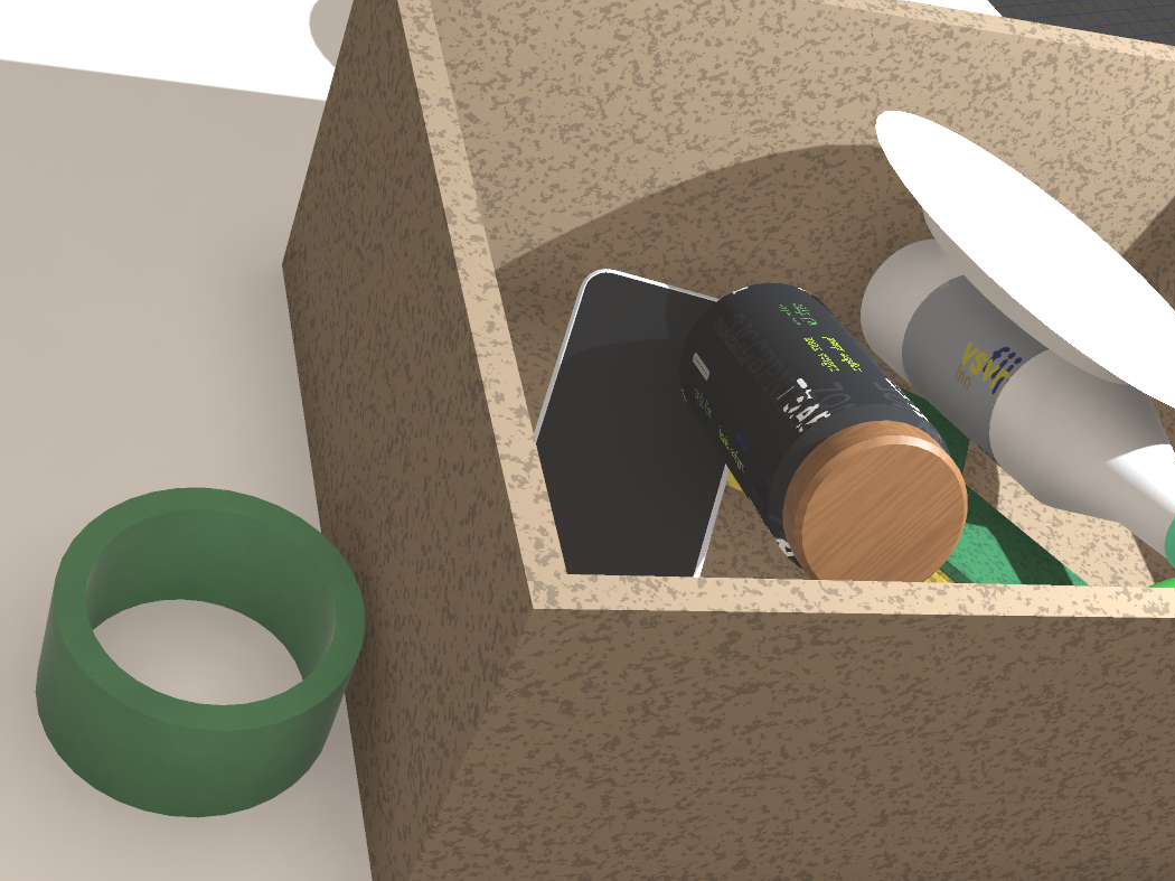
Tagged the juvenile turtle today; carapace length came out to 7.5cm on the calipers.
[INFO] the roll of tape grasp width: 9cm
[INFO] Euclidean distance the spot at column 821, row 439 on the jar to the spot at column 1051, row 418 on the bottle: 16cm
